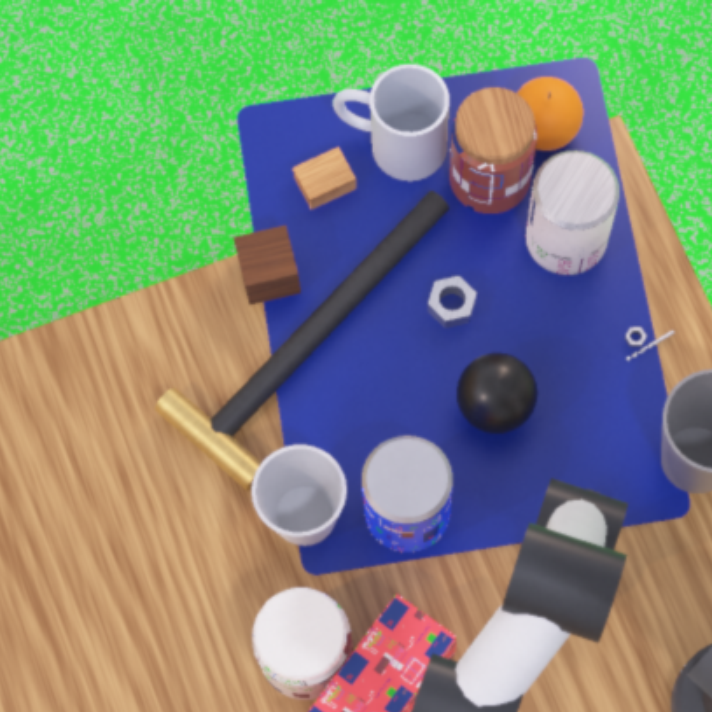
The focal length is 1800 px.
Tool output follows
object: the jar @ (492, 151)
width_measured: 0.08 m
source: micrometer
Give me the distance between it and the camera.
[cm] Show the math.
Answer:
Real size: about 8.0 cm, as given
Edge pixels: (452, 148), (534, 152)
Size in the image = sqrt((534 - 452)^2 + (152 - 148)^2) = 82 px
Distance = focal length * real size / size in the image = 1800 * 8.0 / 82 = 175.6 cm
